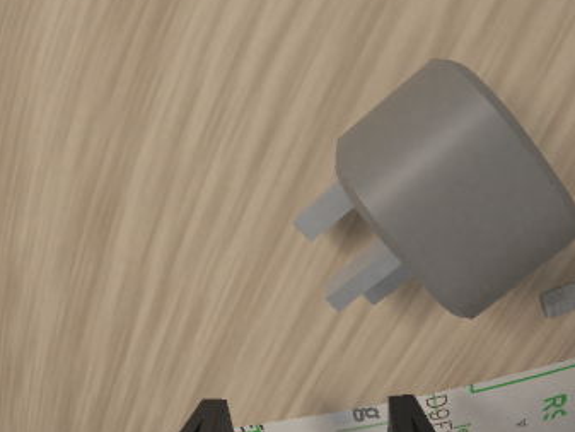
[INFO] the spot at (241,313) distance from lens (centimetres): 14.5
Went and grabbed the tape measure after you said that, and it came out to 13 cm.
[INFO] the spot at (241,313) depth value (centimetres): 13
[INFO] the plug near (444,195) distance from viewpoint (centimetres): 7.3
